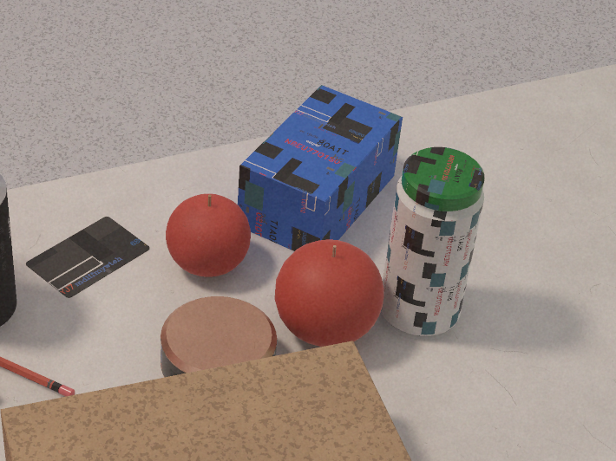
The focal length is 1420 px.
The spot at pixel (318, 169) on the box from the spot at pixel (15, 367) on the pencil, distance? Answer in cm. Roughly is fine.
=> 29
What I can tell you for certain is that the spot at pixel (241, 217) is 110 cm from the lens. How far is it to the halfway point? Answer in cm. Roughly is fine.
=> 55
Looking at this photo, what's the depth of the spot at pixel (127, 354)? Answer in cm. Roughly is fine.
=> 105
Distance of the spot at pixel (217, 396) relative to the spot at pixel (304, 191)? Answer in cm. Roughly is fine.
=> 23
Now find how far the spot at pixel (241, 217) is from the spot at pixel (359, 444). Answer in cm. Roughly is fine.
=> 25
